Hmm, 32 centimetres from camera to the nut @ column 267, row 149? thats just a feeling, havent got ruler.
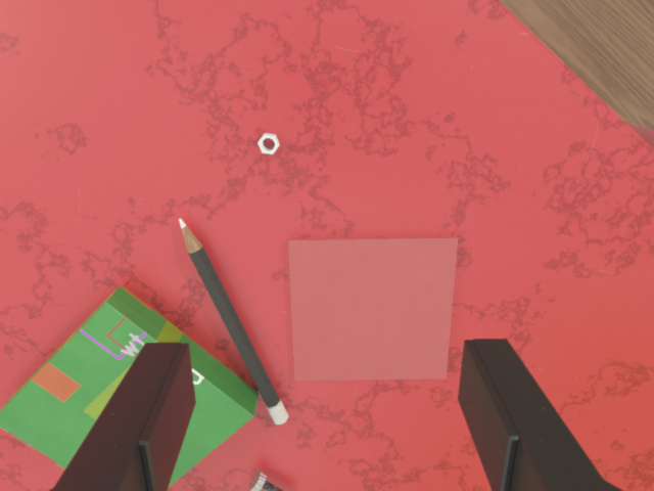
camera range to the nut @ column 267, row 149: 28 centimetres
